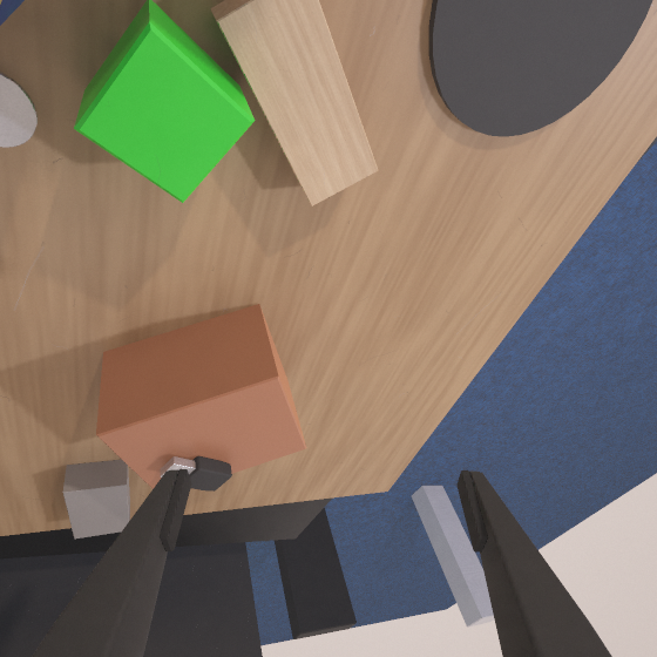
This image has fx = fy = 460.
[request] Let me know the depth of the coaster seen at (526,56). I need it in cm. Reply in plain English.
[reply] Roughly 18.2 cm.
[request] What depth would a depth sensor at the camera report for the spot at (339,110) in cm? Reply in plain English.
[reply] About 16.2 cm.
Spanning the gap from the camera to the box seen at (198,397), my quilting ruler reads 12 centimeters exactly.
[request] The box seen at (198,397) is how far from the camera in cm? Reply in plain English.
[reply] 12 cm, as you mentioned.
